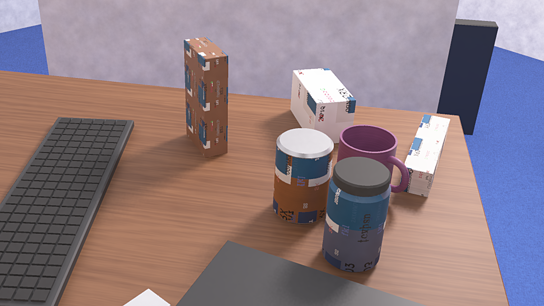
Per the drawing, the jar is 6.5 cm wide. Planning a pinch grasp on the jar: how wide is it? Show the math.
Physical span = 6.5 cm (your figure)
There's nothing to calculate: the width is 6.5 cm.
